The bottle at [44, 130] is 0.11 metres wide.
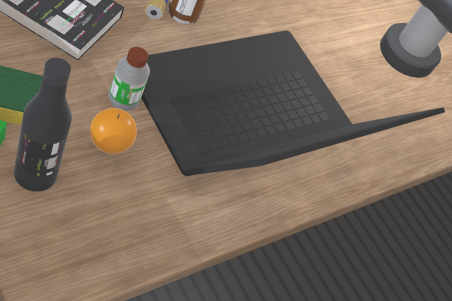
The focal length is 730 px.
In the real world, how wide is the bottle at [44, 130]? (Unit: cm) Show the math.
Actual size = 11.0 cm (from the question)
So the width is 11.0 cm.
